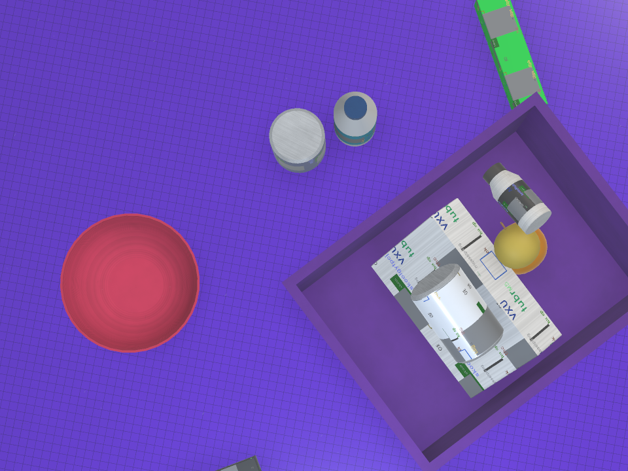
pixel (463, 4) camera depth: 2.15m
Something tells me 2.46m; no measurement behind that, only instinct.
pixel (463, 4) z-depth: 2.15m
